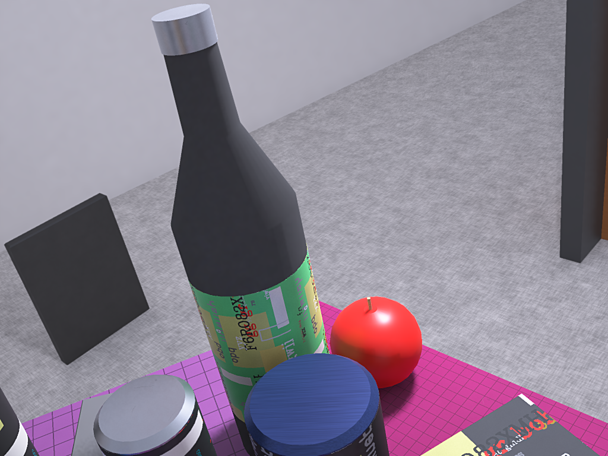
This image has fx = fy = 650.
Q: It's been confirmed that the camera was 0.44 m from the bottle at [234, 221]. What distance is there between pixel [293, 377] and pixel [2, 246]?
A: 3.275 m
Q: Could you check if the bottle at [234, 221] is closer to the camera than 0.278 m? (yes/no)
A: No
